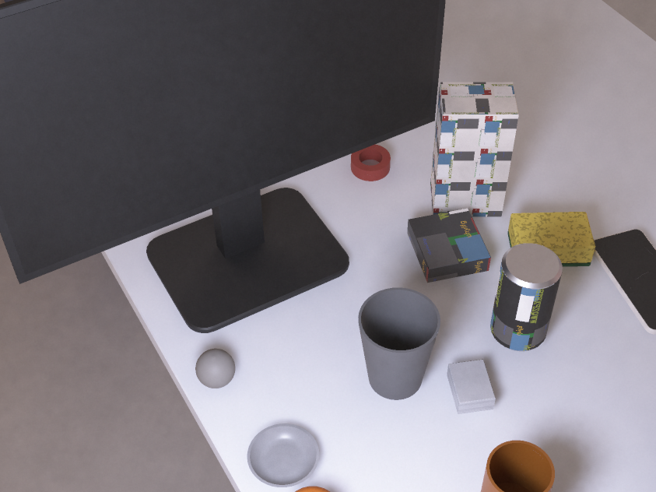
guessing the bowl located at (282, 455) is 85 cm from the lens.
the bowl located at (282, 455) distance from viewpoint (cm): 108
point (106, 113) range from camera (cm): 100
